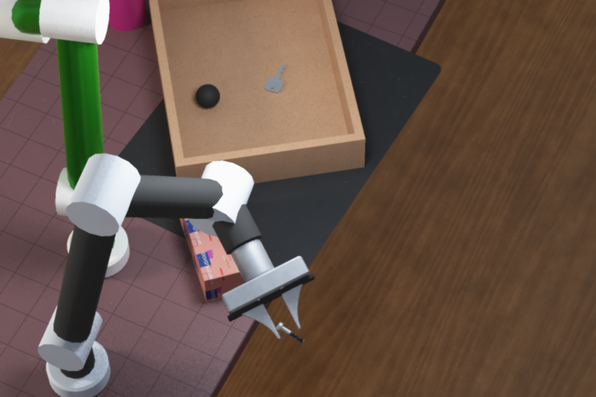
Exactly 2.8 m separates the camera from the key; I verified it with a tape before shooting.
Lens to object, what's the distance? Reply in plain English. The z-distance from the camera to the key is 2.8 m.
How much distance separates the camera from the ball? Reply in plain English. The ball is at a depth of 2.74 m.
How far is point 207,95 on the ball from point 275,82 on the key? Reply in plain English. Going straight from point 207,95 on the ball to point 275,82 on the key covers 0.12 m.
